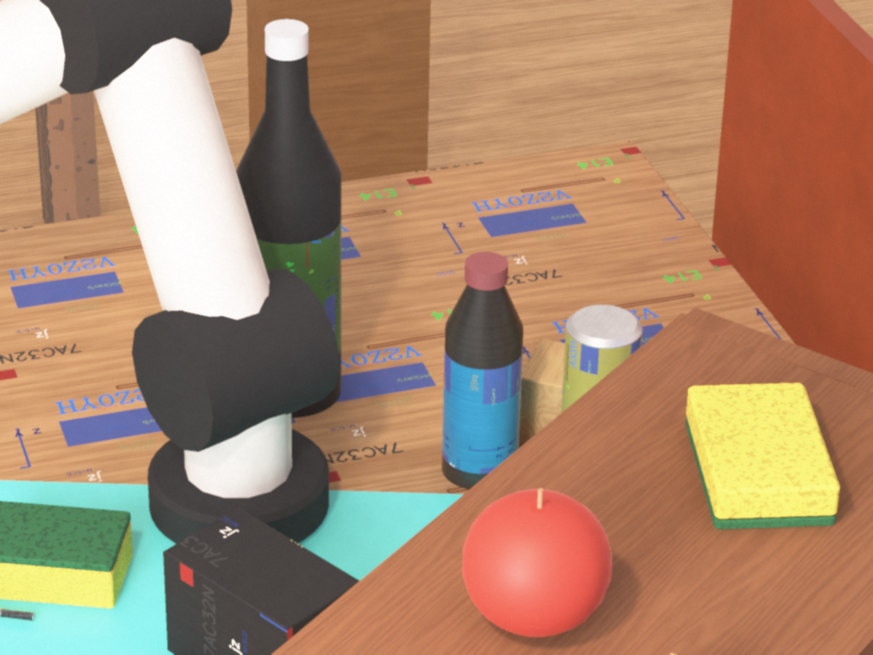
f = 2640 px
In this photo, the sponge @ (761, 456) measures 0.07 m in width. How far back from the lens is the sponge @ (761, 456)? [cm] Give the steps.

Real size ≈ 7.0 cm (from the question)
Edge pixels: (695, 458), (828, 453)
Apparent size = √((828 - 695)² + (458 - 453)²) = 133 px
Depth = focal length · real size / apparent size = 2640 · 7.0 / 133 = 138.9 cm
